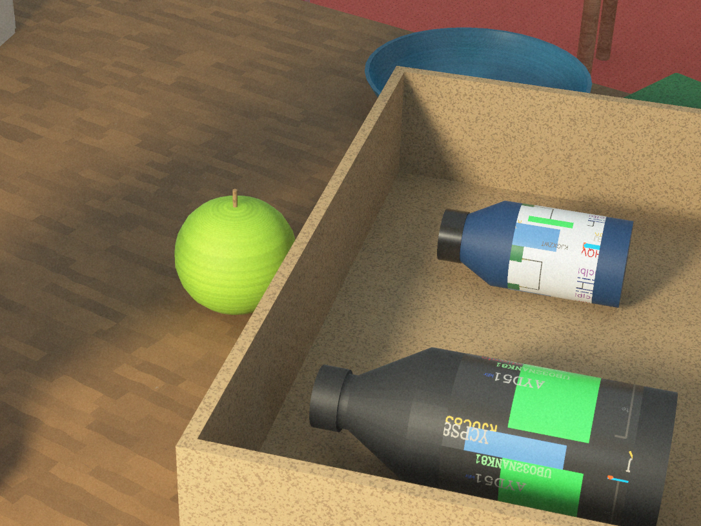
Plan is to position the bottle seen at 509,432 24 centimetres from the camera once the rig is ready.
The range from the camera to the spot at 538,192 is 88.7 centimetres.
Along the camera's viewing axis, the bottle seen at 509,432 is 60.8 centimetres out.
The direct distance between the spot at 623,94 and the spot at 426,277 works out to 29.6 centimetres.
